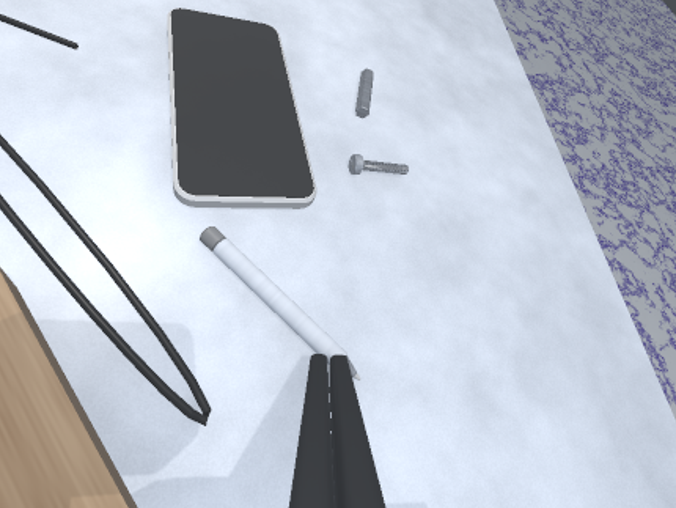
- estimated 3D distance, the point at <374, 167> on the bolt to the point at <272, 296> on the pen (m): 0.103
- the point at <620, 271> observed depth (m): 1.798
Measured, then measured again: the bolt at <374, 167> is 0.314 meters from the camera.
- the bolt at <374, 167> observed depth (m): 0.314
